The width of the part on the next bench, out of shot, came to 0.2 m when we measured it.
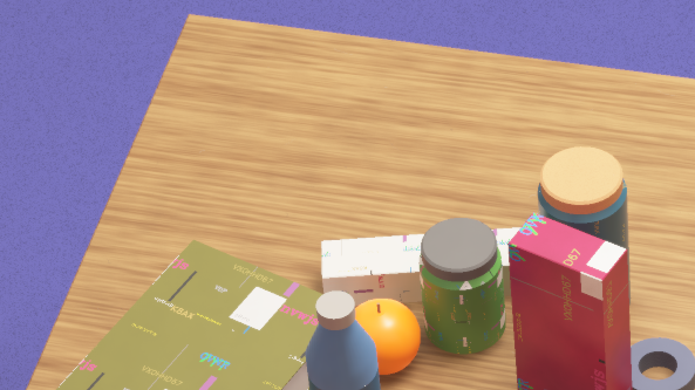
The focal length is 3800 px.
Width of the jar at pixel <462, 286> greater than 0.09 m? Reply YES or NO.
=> NO.
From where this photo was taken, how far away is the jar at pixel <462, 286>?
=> Approximately 3.08 m.
